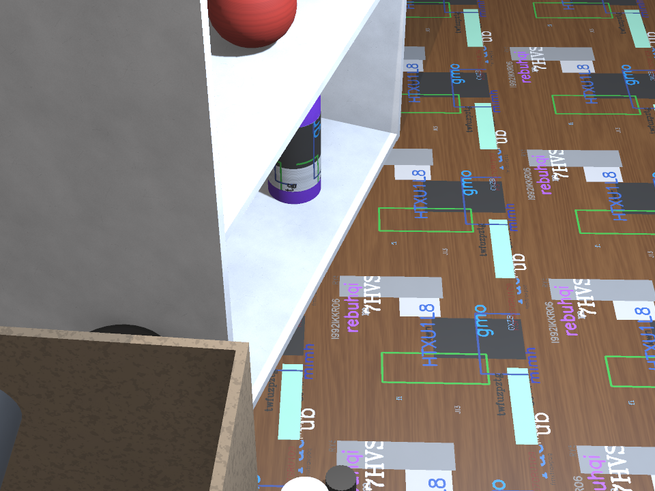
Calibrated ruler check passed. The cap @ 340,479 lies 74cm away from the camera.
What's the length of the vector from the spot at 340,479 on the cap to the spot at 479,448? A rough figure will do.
10cm
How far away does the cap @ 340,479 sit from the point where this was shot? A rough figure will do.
74cm from the camera.
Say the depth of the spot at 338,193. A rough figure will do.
95cm.
